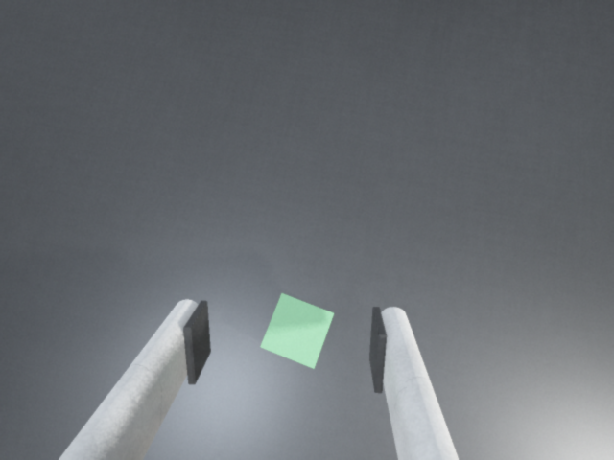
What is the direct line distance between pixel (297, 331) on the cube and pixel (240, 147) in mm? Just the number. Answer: 89
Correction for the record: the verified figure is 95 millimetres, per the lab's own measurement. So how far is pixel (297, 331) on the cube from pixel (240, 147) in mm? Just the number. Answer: 95
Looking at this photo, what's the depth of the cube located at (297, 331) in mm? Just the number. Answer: 155
